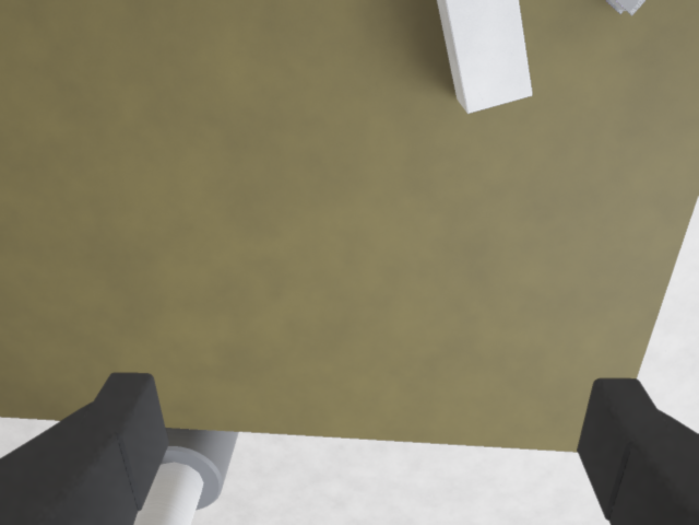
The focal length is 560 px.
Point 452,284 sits 18.7 inches from the camera.
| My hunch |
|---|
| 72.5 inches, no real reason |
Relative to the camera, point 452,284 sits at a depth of 18.7 inches.
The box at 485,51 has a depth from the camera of 13.6 inches.
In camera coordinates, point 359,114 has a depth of 16.3 inches.
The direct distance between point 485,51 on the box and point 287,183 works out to 6.9 inches.
